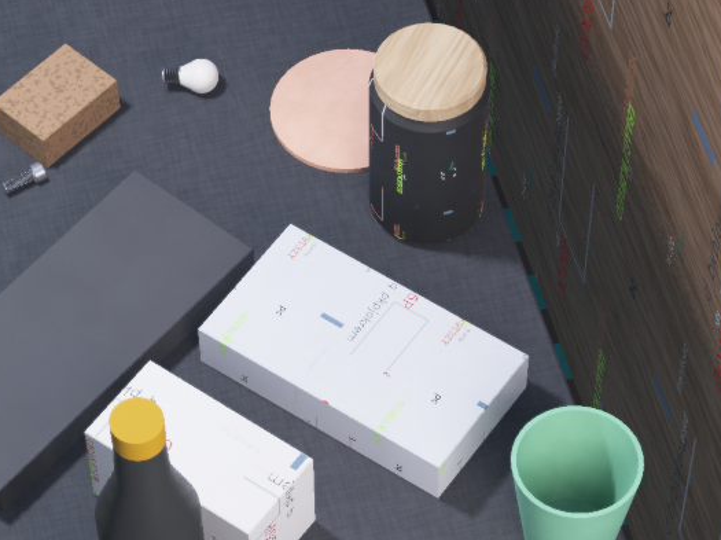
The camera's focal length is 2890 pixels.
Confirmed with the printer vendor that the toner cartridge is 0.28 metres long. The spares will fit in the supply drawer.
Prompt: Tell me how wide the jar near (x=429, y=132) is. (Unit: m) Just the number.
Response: 0.07

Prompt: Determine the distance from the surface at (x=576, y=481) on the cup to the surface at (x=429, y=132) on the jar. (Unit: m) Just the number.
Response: 0.23

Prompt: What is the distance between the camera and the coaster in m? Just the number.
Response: 1.95

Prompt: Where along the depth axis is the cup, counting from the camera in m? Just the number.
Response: 1.77

